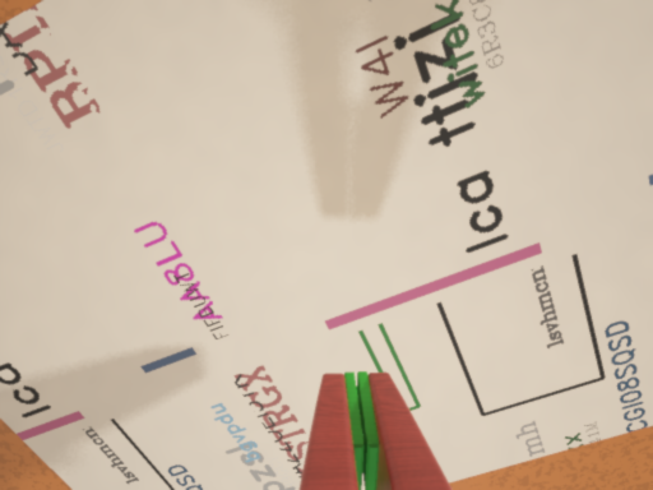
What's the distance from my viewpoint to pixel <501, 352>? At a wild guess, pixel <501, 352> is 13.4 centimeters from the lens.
~15.8 centimeters
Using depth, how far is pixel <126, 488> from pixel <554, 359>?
~17.8 centimeters
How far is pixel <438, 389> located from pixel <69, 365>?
~13.4 centimeters
